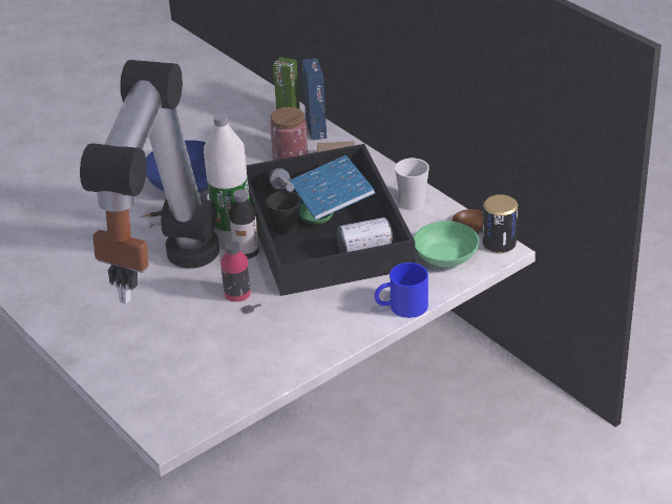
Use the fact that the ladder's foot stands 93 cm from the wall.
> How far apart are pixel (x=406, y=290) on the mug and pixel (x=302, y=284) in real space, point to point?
around 24 cm
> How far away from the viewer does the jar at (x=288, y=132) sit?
around 339 cm
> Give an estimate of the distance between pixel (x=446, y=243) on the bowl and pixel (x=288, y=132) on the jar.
around 49 cm
